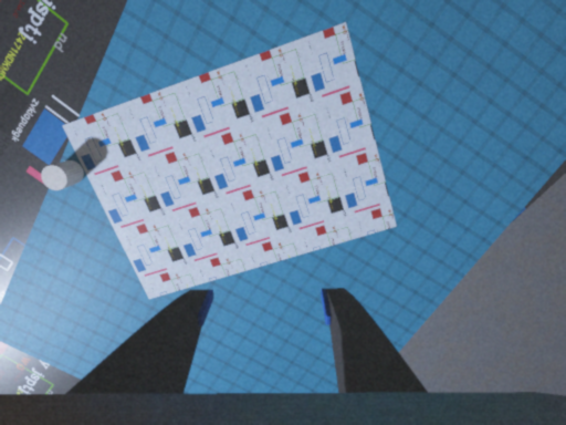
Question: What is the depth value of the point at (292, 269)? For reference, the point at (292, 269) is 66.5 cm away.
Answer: 66.5 cm

